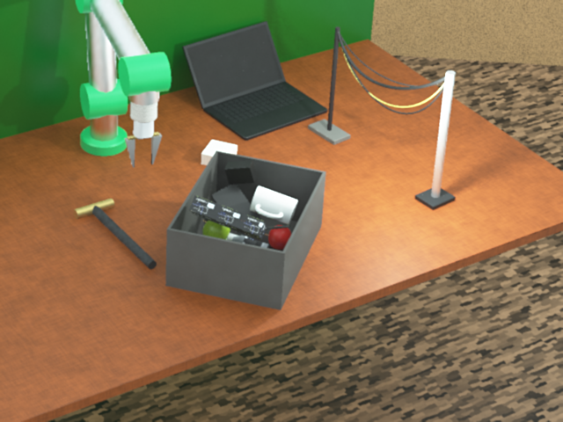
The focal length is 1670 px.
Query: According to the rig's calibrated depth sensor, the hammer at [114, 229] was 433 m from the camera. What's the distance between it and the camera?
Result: About 433 cm, going by the photo. Is 433 m a typo?
